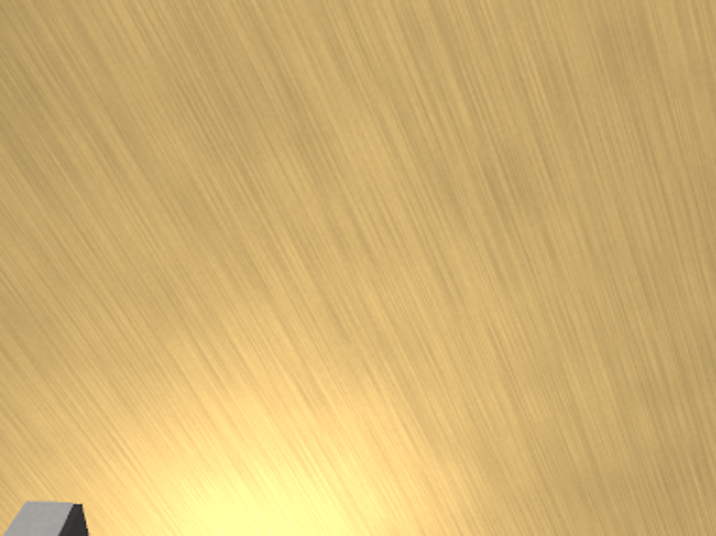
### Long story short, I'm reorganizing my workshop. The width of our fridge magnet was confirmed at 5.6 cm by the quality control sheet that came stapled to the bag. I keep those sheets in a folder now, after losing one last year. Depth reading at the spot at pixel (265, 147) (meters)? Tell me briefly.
Around 0.16 m.

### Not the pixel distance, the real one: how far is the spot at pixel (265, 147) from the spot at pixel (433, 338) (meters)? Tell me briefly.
About 0.056 m.

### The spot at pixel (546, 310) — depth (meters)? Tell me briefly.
Its depth is about 0.173 m.

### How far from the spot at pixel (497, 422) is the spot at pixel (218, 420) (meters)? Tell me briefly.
Around 0.066 m, point to point.

